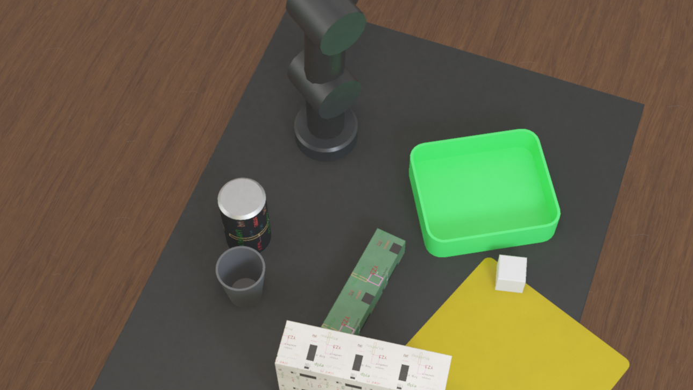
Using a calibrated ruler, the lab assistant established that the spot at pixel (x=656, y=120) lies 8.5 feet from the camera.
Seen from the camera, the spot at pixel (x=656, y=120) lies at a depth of 8.5 feet.
